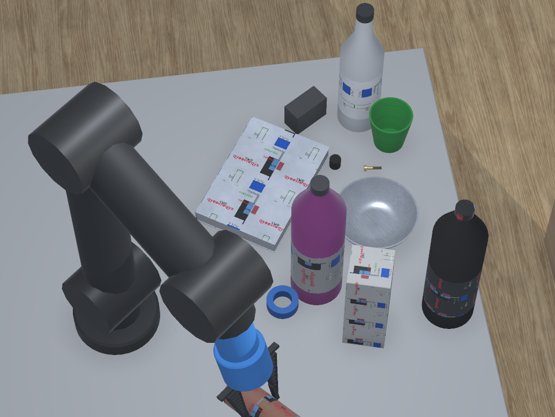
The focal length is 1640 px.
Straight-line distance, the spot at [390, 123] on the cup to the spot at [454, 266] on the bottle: 0.46 m.
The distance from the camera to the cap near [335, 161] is 2.91 m.
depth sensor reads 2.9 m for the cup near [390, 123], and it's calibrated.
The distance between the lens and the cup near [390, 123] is 2.9 m.
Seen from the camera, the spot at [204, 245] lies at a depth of 2.25 m.
